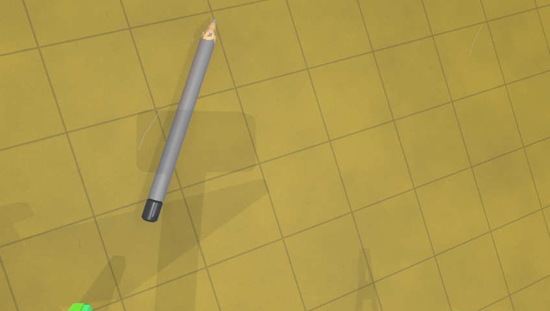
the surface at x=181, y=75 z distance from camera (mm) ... 168
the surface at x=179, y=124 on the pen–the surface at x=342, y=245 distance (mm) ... 104
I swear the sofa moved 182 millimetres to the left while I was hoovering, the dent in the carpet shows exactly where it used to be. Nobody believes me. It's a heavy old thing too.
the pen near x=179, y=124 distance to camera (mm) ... 159
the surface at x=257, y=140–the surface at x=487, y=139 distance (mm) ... 139
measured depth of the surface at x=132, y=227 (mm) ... 160
